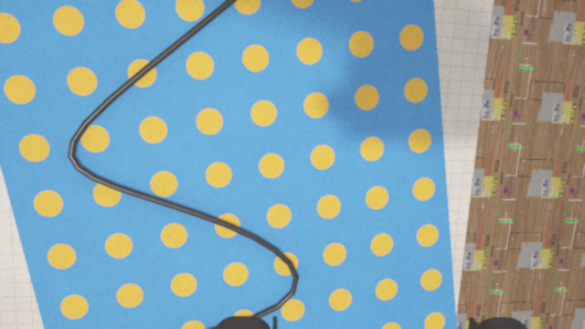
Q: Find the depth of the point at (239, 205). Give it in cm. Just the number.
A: 38.3
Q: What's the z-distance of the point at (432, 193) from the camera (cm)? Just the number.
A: 41.2
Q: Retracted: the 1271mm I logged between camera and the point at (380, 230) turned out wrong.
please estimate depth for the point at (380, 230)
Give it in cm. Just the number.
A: 41
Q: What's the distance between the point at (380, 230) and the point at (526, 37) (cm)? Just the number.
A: 127.4
